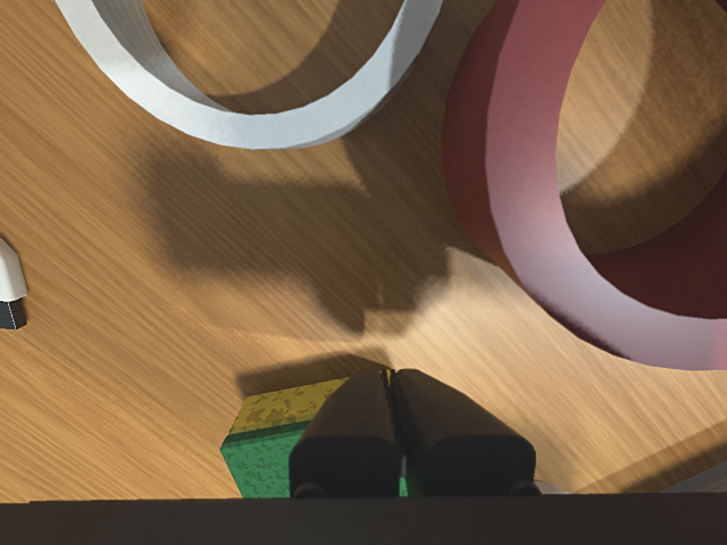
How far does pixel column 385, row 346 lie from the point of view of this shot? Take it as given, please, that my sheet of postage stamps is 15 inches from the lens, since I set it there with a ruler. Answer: Depth: 5.2 inches.
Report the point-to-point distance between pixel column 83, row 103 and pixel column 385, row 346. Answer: It comes to 4.9 inches.
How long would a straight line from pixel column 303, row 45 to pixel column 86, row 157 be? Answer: The distance is about 3.1 inches.
